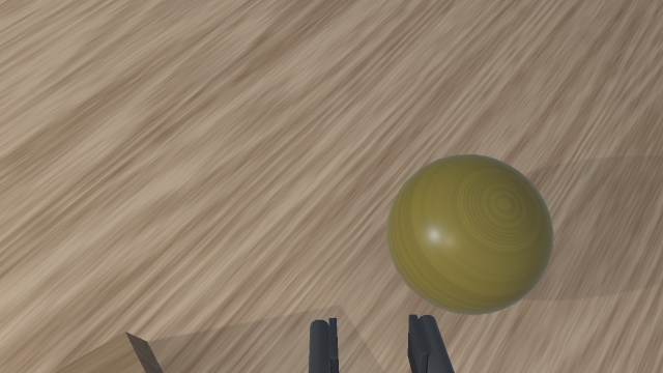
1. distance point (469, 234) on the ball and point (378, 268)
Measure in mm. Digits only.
65
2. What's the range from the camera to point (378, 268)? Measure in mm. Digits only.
214
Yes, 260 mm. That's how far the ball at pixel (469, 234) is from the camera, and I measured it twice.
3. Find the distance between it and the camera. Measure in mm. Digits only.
260
